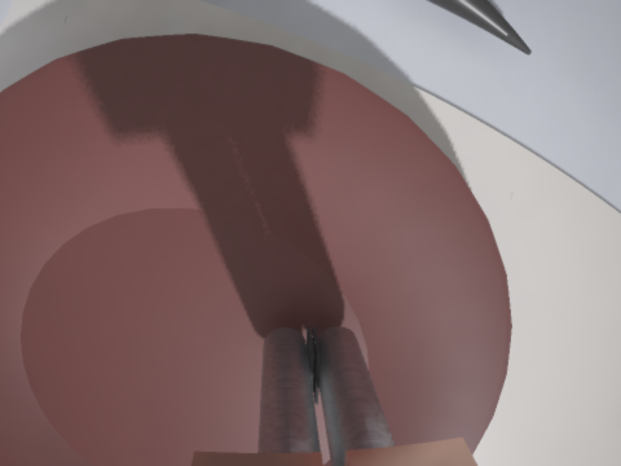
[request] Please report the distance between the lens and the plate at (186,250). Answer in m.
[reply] 0.119
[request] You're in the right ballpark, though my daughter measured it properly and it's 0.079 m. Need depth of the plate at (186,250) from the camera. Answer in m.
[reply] 0.079
